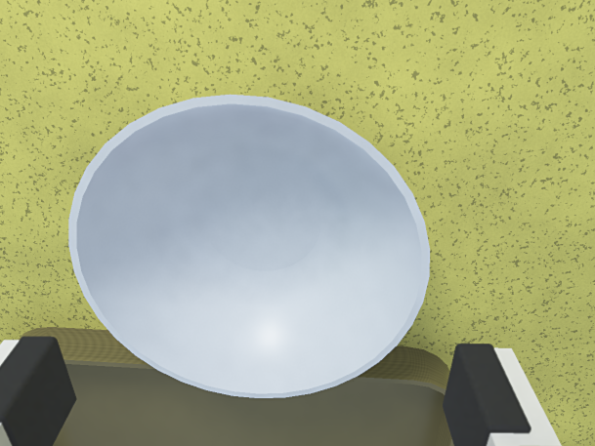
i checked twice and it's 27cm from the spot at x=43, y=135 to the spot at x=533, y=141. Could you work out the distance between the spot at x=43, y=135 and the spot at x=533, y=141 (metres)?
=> 0.27
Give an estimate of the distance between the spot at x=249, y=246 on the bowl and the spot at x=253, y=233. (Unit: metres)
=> 0.01
